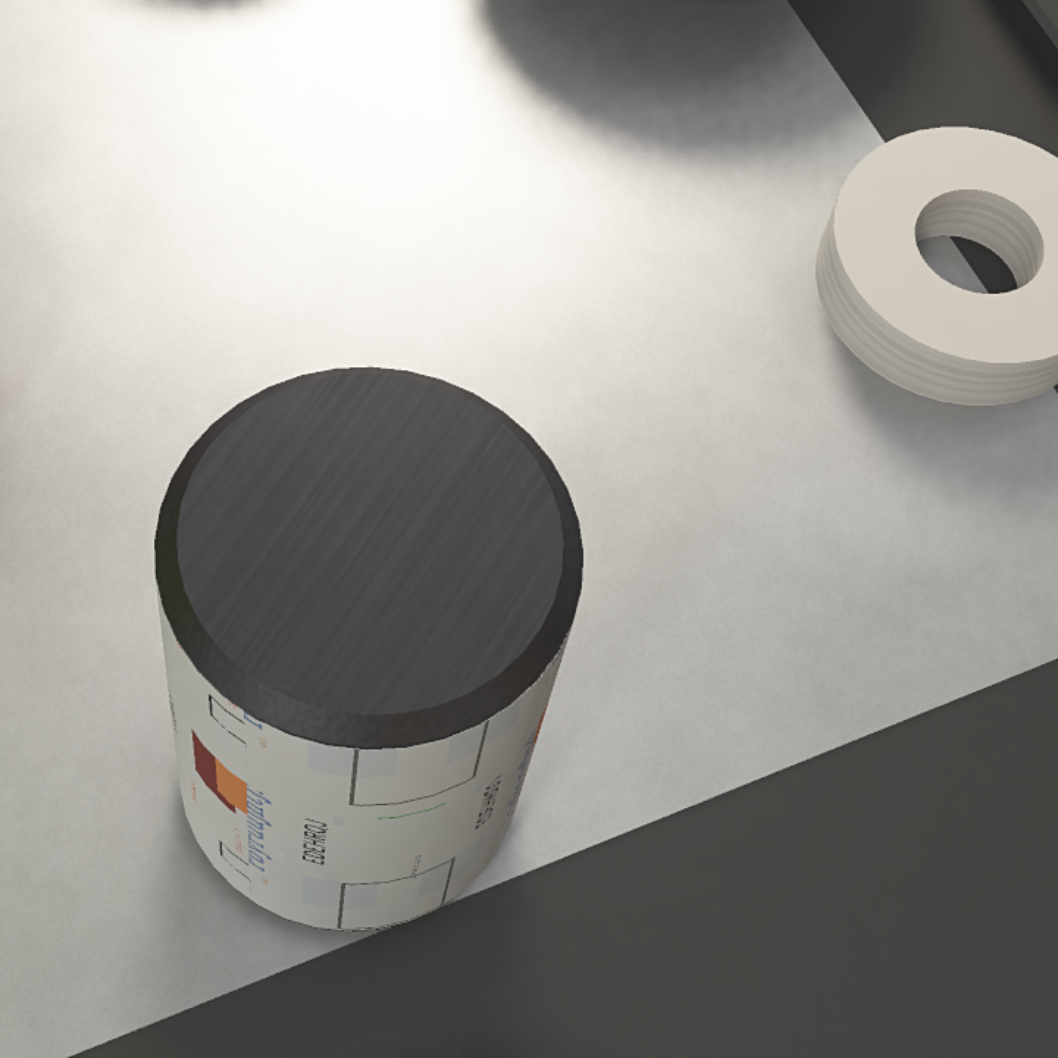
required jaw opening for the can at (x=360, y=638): 72 mm
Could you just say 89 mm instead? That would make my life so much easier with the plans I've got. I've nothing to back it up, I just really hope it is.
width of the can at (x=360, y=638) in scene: 72 mm
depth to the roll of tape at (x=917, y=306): 472 mm
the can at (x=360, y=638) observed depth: 324 mm
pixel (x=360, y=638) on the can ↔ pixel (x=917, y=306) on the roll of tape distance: 213 mm
